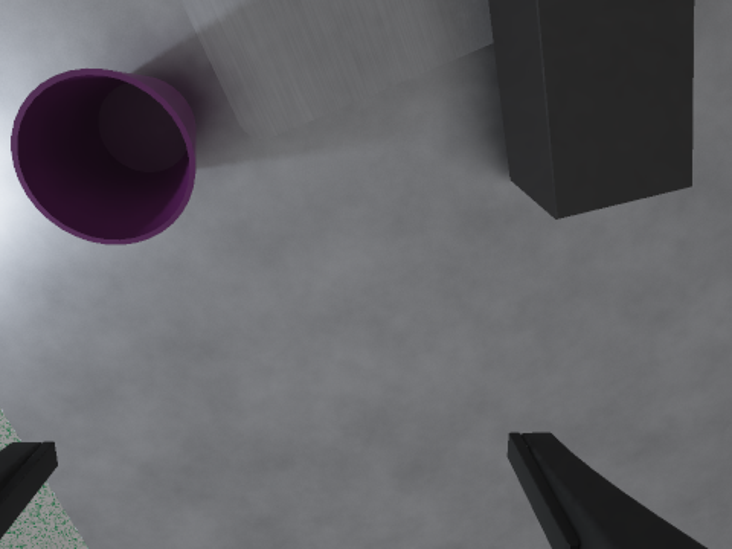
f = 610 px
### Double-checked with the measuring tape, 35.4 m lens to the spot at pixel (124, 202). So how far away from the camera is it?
35.4 m can't be right. It looks like about 35.4 cm.

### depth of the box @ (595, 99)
around 32.1 cm

